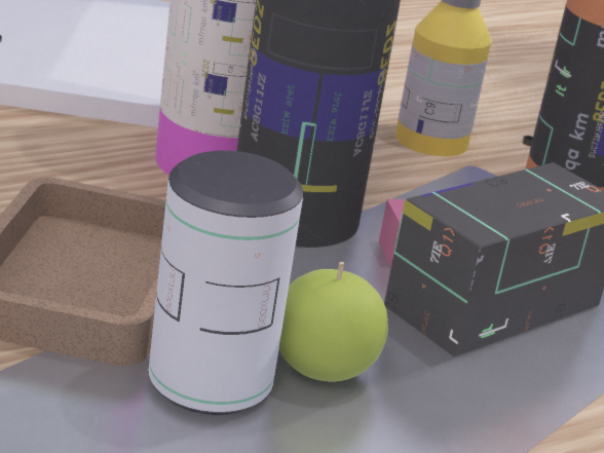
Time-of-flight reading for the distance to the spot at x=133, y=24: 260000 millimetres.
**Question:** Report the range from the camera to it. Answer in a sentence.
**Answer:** That 260000 millimetres doesn't fit this picture. I'd estimate 1108 millimetres.

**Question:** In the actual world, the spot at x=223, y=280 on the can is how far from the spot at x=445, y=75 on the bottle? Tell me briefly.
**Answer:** About 396 millimetres apart.

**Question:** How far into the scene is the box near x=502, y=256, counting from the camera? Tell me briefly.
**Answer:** Approximately 729 millimetres.

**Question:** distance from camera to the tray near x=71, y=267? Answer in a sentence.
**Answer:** It's roughly 768 millimetres from the lens.

